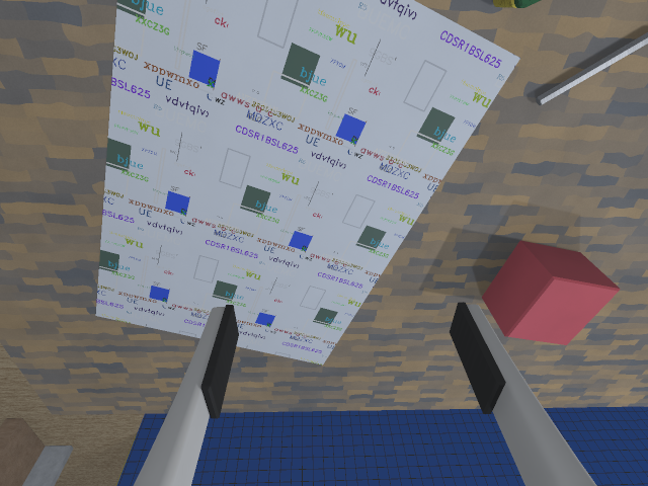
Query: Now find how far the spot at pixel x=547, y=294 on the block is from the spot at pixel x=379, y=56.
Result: 194 mm
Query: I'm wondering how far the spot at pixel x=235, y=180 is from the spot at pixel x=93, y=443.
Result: 2725 mm
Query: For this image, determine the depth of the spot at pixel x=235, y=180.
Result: 234 mm
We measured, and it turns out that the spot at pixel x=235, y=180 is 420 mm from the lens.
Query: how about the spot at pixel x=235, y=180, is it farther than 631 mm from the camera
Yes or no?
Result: no
